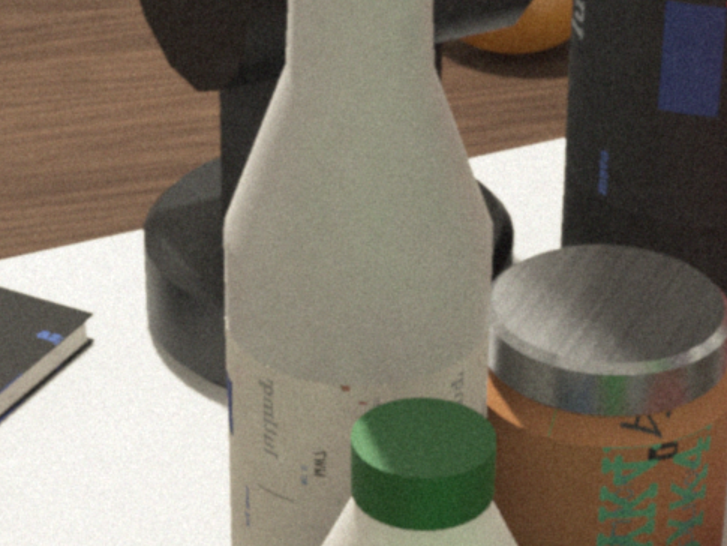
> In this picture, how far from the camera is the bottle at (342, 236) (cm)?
roughly 54.1cm
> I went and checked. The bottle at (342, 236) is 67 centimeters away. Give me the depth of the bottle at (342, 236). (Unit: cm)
67cm
